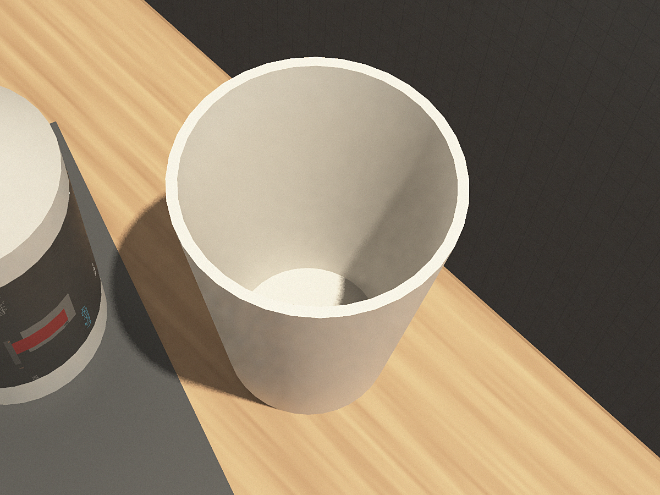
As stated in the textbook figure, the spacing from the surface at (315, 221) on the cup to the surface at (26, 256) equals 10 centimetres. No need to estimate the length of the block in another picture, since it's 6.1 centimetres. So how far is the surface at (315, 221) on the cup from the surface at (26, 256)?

10 centimetres

